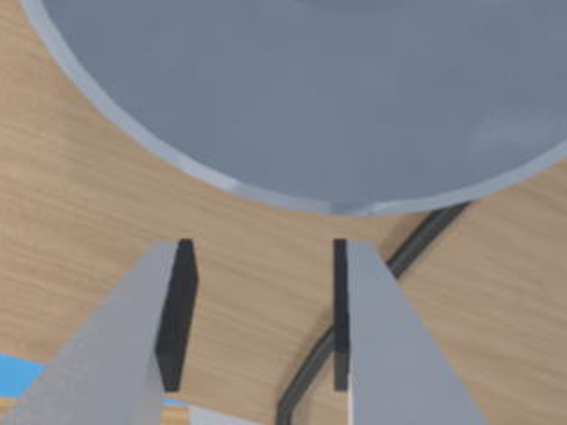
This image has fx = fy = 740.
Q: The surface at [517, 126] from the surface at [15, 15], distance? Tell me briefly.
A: The distance is about 3.8 inches.
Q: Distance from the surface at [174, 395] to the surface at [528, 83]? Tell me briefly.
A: They're about 5.8 inches apart.
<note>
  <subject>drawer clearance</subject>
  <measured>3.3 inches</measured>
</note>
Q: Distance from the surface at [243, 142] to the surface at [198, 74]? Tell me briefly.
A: Straight line: 0.6 inches.
